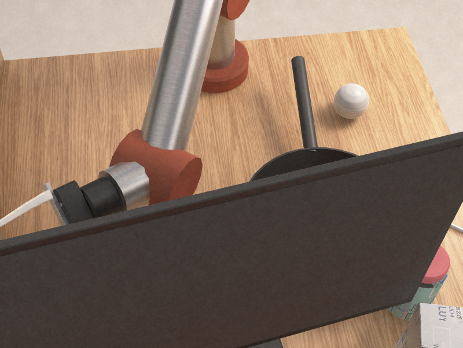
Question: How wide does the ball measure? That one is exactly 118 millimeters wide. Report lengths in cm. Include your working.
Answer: Physical size ≈ 11.8 cm (your figure)
So the width is 11.8 cm.
